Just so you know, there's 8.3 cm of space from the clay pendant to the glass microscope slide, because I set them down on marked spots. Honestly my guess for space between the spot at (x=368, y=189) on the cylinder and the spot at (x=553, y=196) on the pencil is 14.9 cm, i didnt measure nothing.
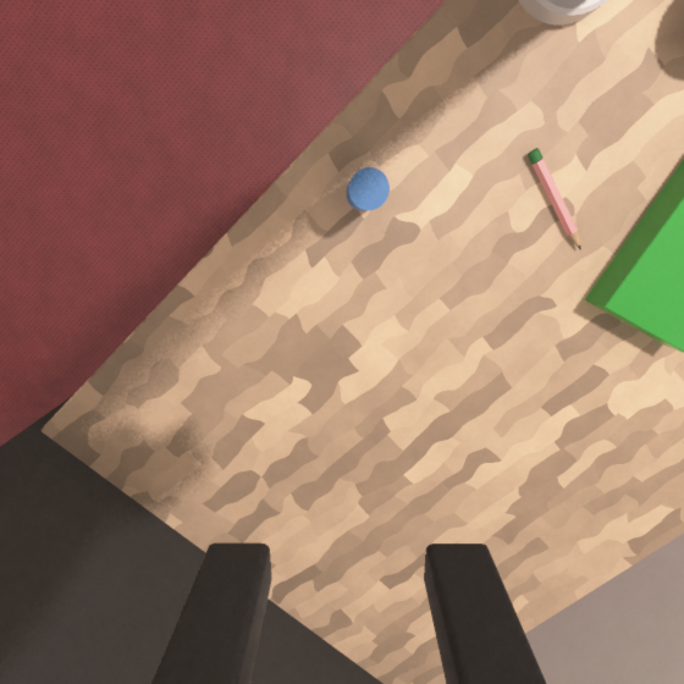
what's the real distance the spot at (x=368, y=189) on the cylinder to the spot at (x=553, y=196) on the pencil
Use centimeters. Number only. 18.2
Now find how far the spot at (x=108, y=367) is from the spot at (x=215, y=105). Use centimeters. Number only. 78.5
